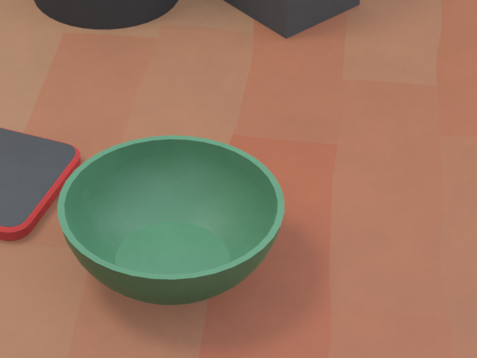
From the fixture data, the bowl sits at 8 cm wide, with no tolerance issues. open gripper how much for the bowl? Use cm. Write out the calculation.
Actual span: about 8.0 cm (given)
So the width is 8.0 cm.
